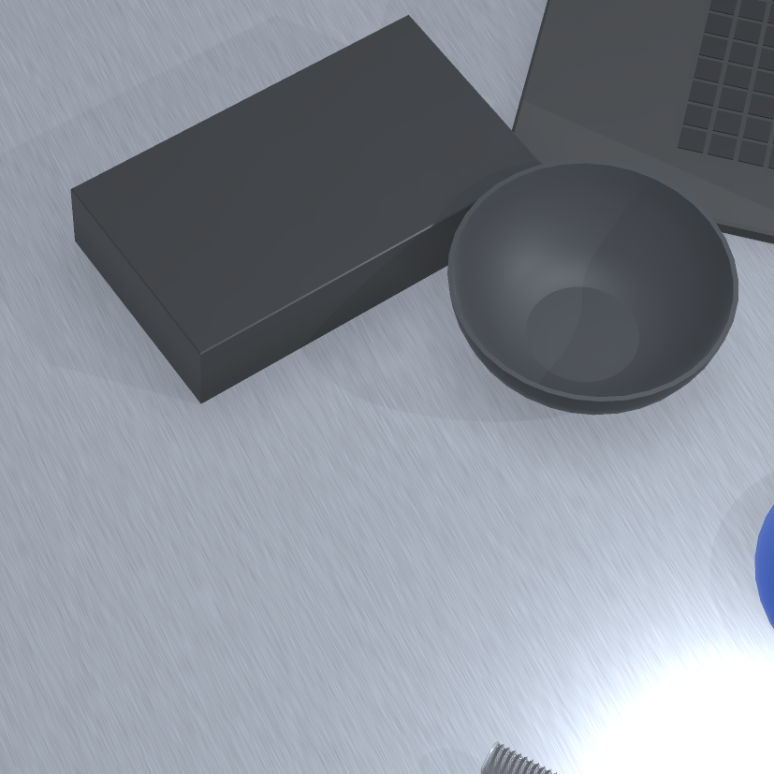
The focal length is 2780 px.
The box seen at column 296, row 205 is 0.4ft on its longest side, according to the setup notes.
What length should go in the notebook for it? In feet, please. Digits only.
0.4

